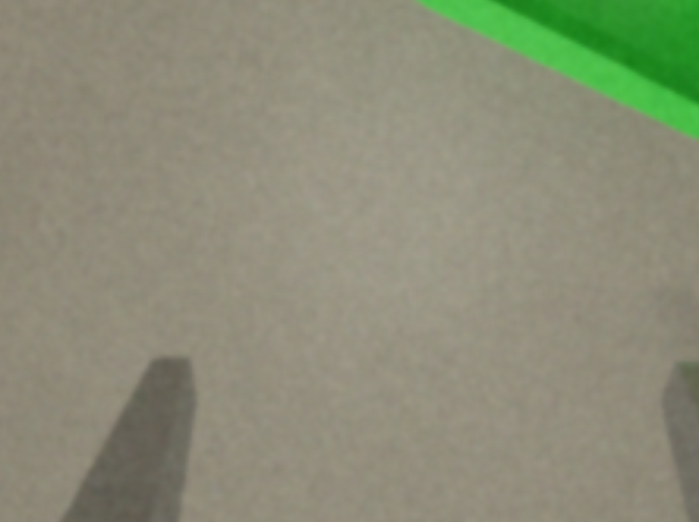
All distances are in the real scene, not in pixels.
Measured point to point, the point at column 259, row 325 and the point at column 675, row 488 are 16.5 cm apart.
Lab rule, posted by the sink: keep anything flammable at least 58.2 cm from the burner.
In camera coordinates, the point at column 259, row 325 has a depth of 29.2 cm.
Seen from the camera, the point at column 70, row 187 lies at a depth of 26.5 cm.
